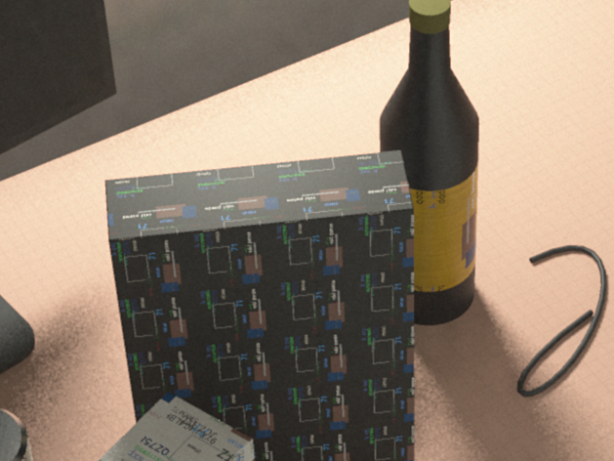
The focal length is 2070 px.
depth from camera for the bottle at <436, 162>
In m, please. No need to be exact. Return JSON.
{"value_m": 1.5}
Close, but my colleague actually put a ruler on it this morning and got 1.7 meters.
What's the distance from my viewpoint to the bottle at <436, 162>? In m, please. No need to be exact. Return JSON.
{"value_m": 1.7}
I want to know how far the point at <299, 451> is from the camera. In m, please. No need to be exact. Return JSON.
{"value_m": 1.6}
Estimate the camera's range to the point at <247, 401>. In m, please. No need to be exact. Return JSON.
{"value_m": 1.6}
